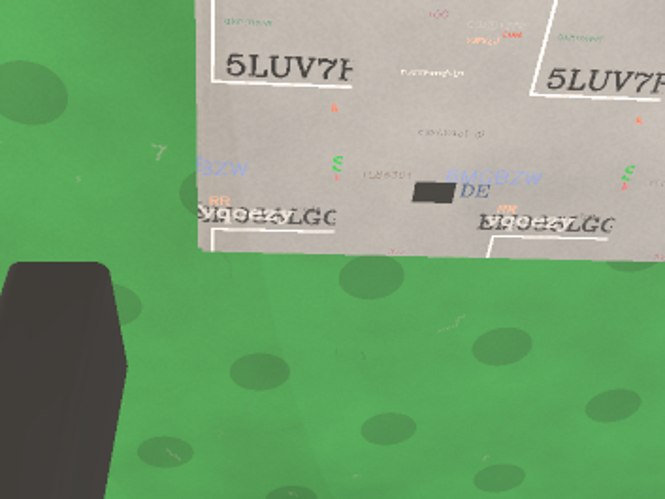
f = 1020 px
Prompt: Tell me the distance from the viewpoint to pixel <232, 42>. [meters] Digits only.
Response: 0.173

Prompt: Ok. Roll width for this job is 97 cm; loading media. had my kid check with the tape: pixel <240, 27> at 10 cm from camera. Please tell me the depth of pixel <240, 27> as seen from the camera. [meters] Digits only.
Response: 0.1

